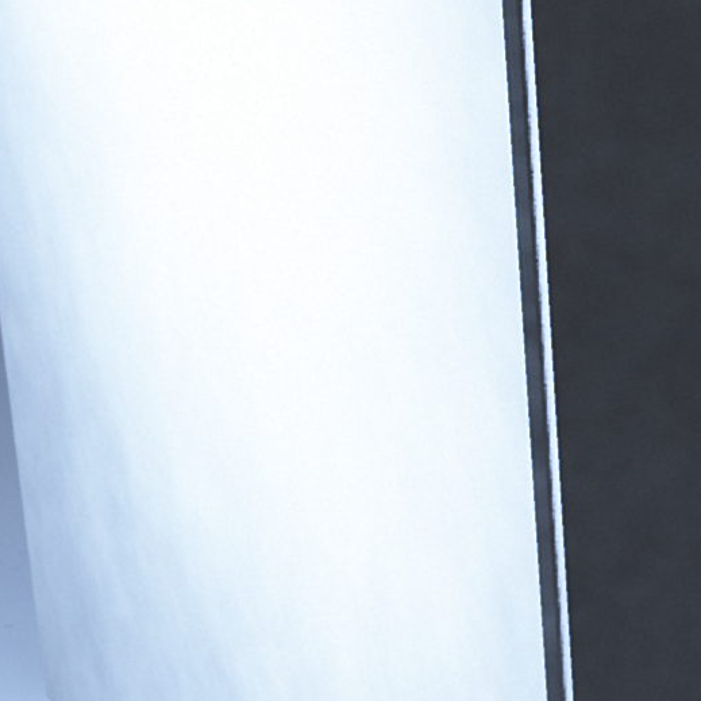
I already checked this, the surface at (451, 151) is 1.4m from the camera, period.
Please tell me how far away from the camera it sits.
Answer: 1.4m.
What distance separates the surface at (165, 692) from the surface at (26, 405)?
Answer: Approximately 0.148m.
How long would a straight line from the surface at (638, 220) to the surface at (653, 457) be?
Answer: Approximately 0.074m.
